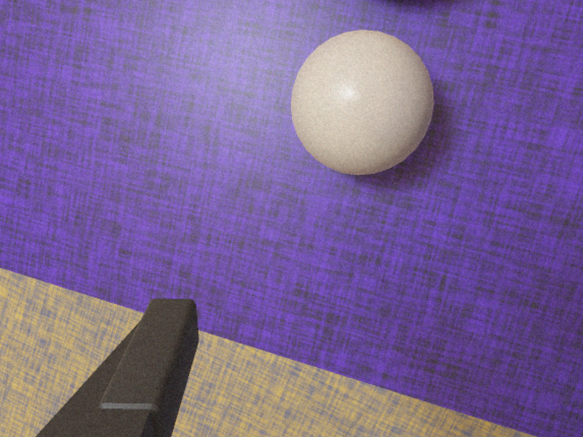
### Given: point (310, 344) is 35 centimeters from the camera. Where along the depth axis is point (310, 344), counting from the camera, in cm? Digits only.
35

